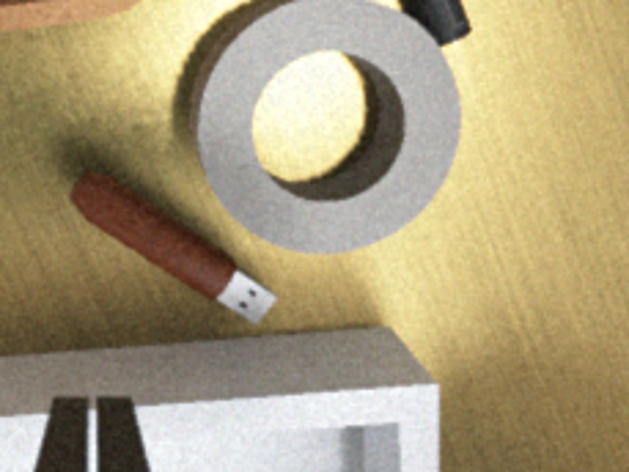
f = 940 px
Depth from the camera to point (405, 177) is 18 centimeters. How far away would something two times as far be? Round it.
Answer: 36 centimeters
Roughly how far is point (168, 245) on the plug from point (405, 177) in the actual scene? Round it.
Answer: 5 centimeters
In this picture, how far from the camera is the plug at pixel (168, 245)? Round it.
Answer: 18 centimeters
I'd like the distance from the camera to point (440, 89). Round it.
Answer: 18 centimeters
